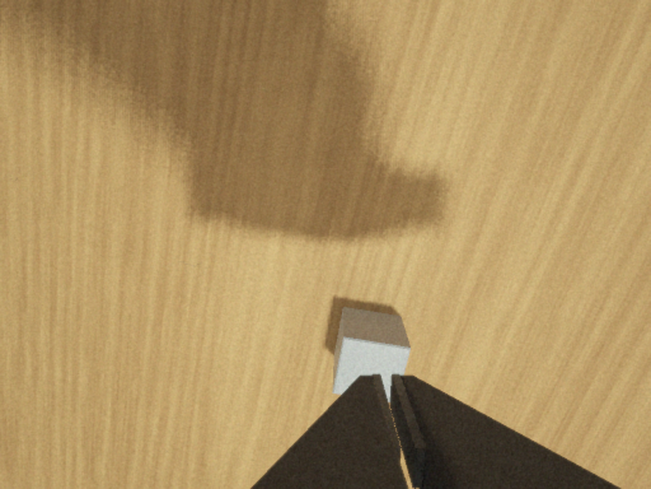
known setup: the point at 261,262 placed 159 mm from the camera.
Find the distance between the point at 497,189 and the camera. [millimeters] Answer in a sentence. The range from the camera to the point at 497,189 is 145 mm.
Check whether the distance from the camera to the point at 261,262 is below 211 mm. Yep.
